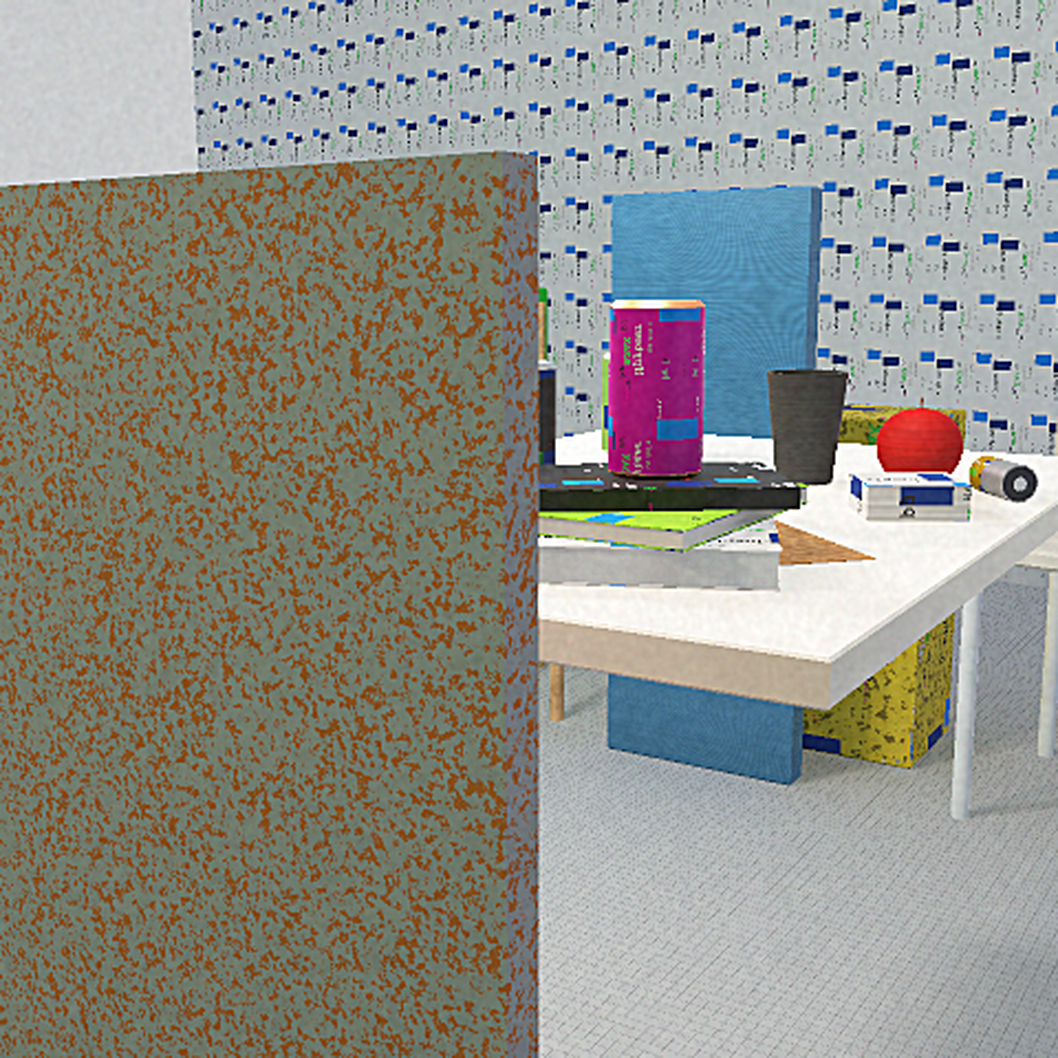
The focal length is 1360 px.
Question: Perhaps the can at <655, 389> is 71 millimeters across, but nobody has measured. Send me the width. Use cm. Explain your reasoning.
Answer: Distance from the camera ~ 93.2 cm
Endpoints: (609, 390), (702, 390)
Apparent size = 702 - 609 = 93 px
Real size = distance from the camera * apparent size / focal length = 93.2 * 93 / 1360 = 6.4 cm
